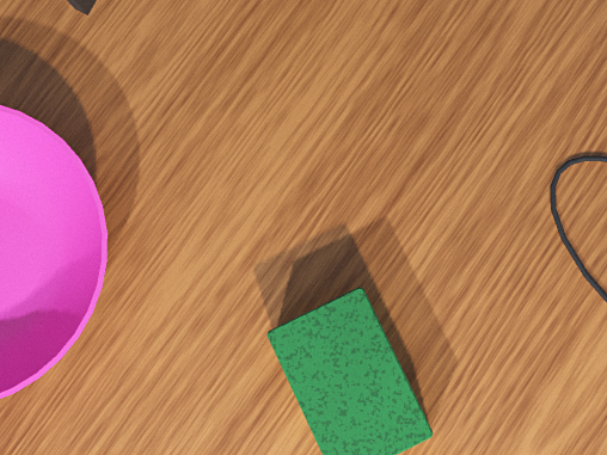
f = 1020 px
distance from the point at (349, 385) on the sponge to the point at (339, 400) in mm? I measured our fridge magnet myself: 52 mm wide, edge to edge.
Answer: Around 10 mm, point to point.
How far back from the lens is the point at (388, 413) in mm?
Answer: Around 565 mm.
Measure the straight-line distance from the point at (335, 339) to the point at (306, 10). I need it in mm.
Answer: About 209 mm apart.
